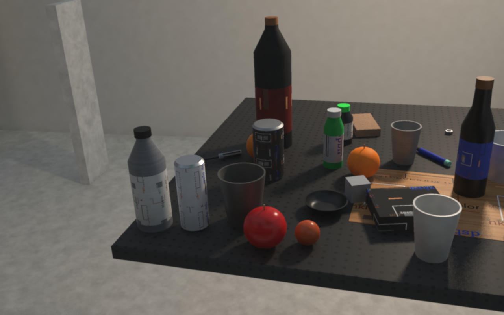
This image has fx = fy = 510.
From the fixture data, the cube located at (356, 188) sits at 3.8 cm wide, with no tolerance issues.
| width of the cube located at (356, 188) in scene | 3.8 cm |
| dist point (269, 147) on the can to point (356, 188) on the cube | 18.4 cm |
